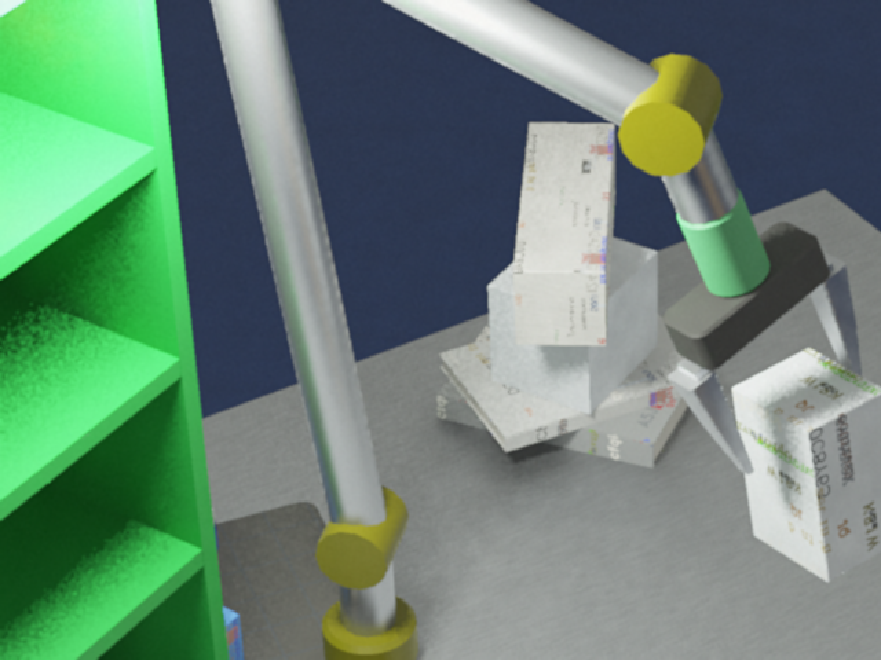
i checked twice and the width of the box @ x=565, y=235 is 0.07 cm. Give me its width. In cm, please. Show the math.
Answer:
0.07 cm can't be right, so I'll go by the picture.
Distance ≈ 222.4 cm
Edge pixels: (517, 231), (612, 237)
Span in pixels = √((612 - 517)² + (237 - 231)²) = 95 px
Focal length ≈ 2940 px
True span = distance · span in pixels / focal length = 222.4 · 95 / 2940 = 7.2 cm
